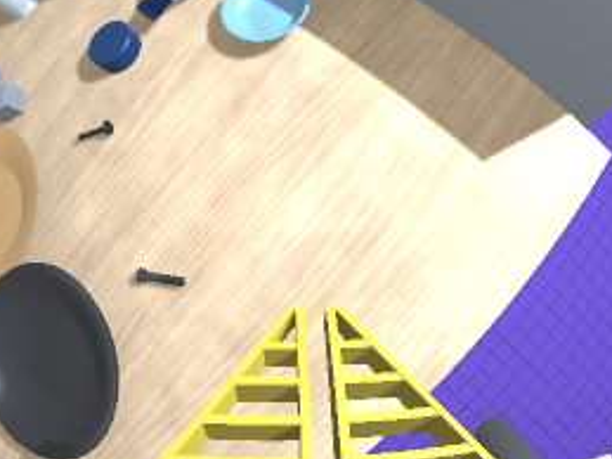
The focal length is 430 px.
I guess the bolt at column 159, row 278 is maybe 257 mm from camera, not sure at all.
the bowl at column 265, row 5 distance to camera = 357 mm
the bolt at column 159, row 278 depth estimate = 332 mm
